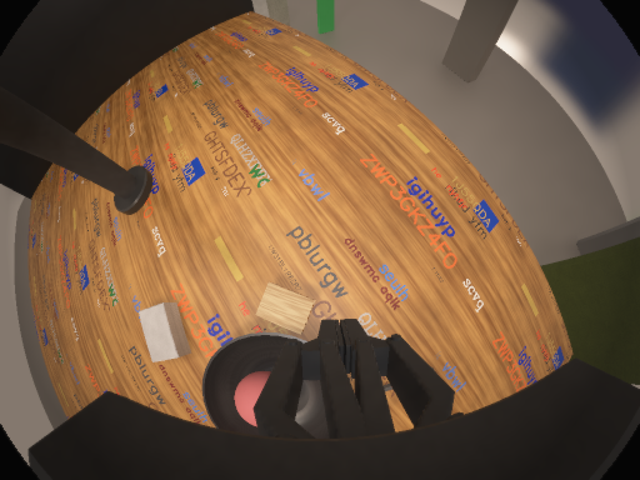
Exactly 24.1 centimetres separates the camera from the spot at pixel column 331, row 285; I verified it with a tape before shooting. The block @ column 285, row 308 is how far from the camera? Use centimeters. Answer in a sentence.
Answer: The scene depth at the block @ column 285, row 308 is 21 centimetres.
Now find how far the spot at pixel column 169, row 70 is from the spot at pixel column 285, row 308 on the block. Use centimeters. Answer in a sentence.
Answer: The 3D distance between the spot at pixel column 285, row 308 on the block and the spot at pixel column 169, row 70 comes to 61 centimetres.
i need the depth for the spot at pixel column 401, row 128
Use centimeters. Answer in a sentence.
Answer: The spot at pixel column 401, row 128 is at a depth of 28.9 centimetres.
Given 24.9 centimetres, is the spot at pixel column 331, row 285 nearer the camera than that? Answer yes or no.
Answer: Yes.
